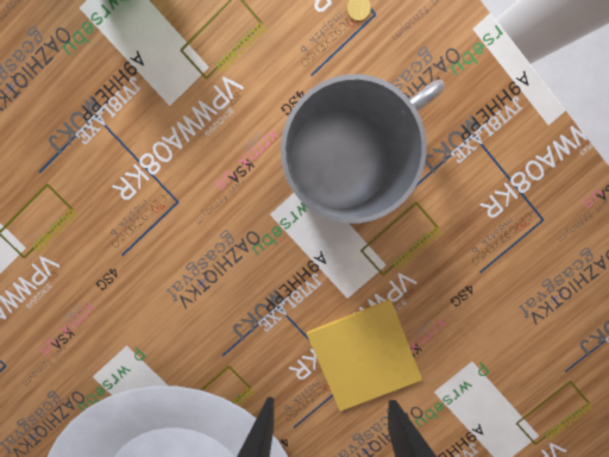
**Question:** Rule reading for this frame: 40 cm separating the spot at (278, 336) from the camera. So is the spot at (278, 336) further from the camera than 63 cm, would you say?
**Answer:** No

